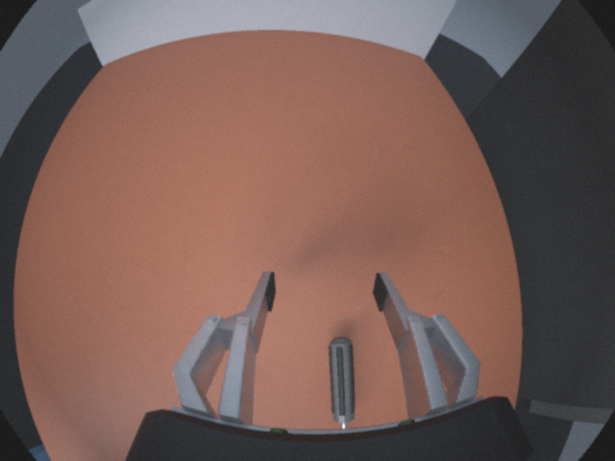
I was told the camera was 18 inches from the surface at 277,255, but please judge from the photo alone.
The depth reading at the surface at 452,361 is 3 inches.
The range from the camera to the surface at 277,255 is 6 inches.
